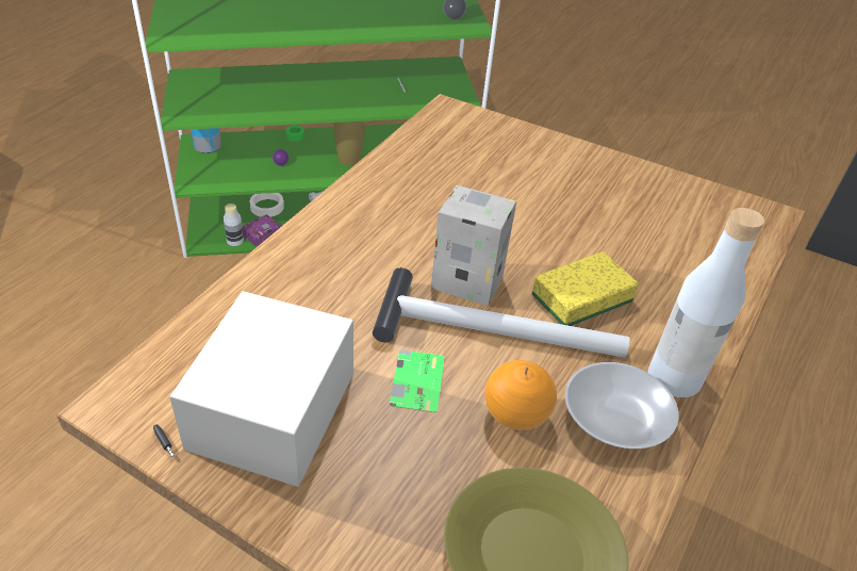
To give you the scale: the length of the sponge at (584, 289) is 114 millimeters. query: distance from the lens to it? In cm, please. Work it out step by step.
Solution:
True span ≈ 11.4 cm, as given
Edge pixels: (542, 304), (627, 273)
Span in pixels = sqrt((627 - 542)^2 + (304 - 273)^2) = 90 px
Focal length ≈ 770 px
Depth = focal length * true span / span in pixels = 770 * 11.4 / 90 = 97.5 cm
